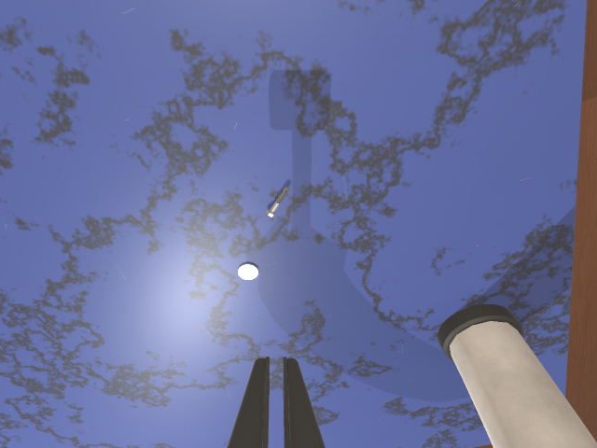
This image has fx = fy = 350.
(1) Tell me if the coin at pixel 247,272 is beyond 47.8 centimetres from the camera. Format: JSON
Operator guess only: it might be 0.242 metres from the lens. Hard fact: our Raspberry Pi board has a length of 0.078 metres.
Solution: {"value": false}
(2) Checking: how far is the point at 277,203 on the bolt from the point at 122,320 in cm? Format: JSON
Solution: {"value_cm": 24.5}
